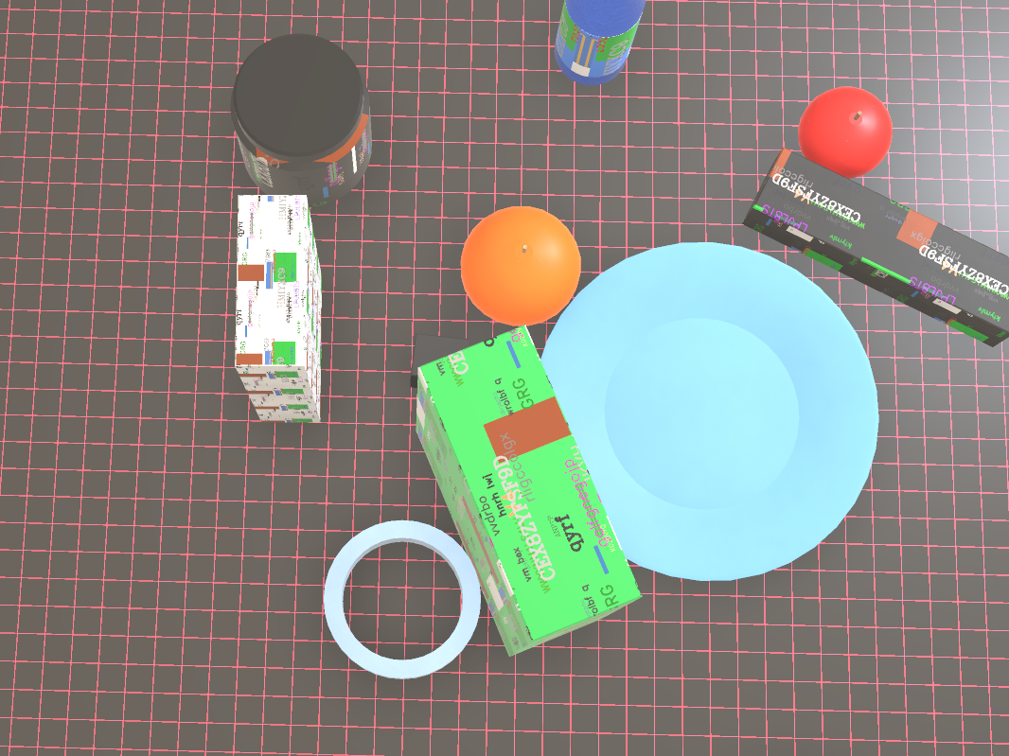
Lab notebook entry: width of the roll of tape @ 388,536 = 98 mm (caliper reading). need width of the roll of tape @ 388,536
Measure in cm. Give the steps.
True size = 9.8 cm (your figure)
No estimate is needed, so the answer is 9.8 cm.
